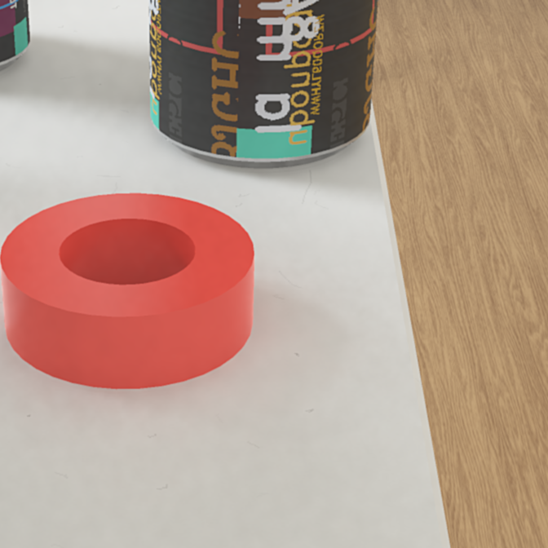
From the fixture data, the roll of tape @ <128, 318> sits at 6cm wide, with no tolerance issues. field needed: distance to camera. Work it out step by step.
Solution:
Real span ≈ 6.0 cm (given)
Edge pixels: (2, 291), (253, 291)
Apparent span = 253 − 2 = 251 px
Focal length ≈ 1500 px
Distance = focal length × real span ÷ apparent span = 1500 × 6.0 ÷ 251 = 35.9 cm
